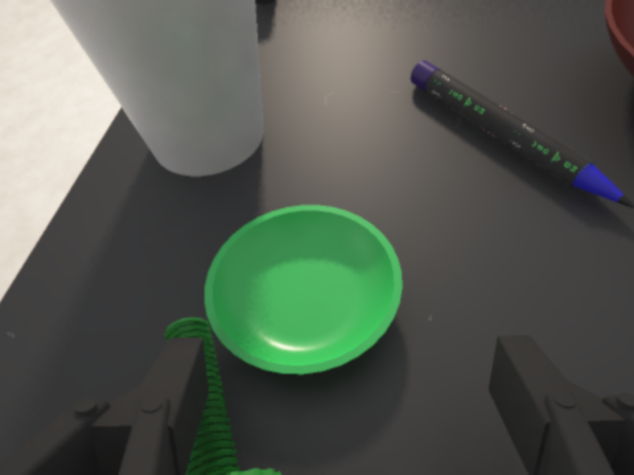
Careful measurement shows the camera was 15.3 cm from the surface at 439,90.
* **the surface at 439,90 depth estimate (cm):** 15.3
